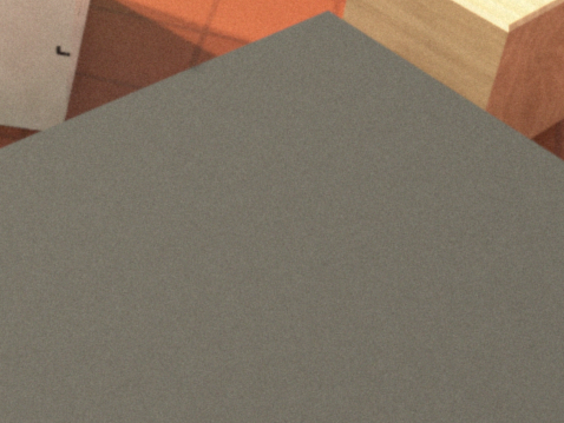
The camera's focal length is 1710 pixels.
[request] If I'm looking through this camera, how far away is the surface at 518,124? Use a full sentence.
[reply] The camera sees the surface at 518,124 at a depth of 438 mm.
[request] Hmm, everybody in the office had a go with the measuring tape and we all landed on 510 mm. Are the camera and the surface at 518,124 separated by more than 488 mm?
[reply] Yes.
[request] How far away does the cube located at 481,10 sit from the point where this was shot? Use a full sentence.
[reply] The distance between the lens and the cube located at 481,10 is 474 mm.
